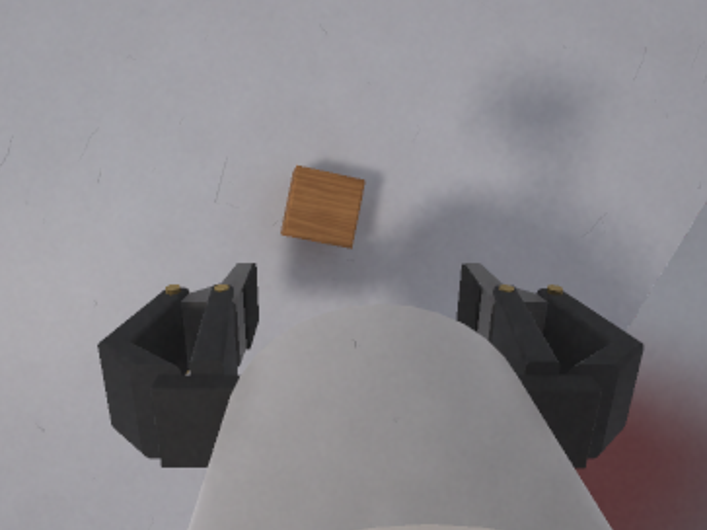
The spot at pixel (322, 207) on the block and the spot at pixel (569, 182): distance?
The Euclidean distance from the spot at pixel (322, 207) on the block to the spot at pixel (569, 182) measures 14.6 cm.
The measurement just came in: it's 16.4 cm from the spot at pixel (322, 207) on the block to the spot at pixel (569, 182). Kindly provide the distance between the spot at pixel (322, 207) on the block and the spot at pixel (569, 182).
A straight line from the spot at pixel (322, 207) on the block to the spot at pixel (569, 182) would be 16.4 cm long.
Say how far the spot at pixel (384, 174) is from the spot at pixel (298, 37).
In the real scene, the spot at pixel (384, 174) and the spot at pixel (298, 37) are separated by 9.1 cm, point to point.
